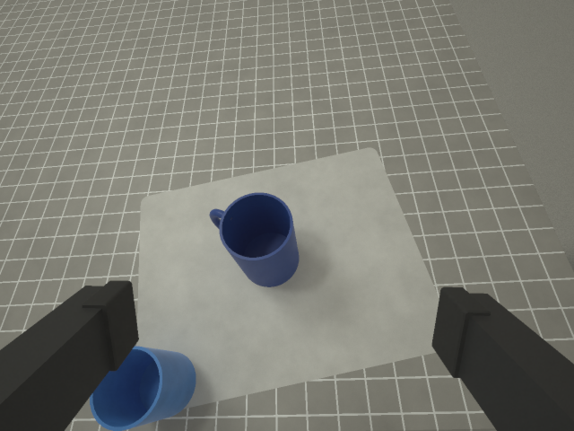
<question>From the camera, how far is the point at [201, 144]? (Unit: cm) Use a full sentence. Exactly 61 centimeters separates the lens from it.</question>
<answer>The camera sees the point at [201, 144] at a depth of 61 centimeters.</answer>
